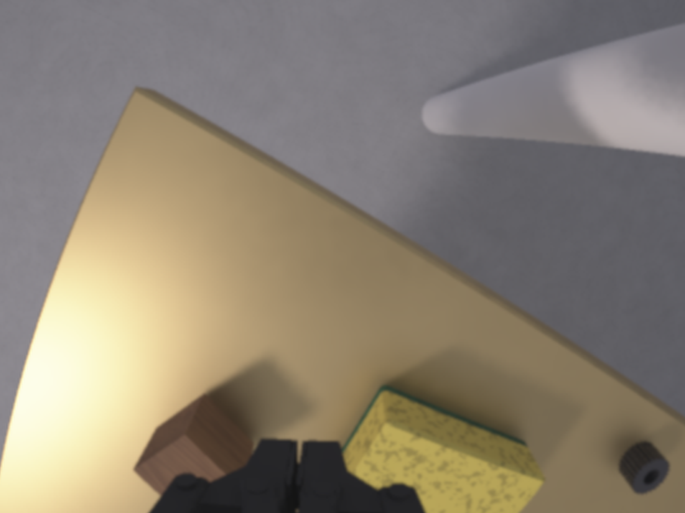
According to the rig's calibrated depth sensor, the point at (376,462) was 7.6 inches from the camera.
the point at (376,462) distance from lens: 7.6 inches
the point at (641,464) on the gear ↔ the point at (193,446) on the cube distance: 8.8 inches
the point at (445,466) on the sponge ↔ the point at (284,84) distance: 33.8 inches
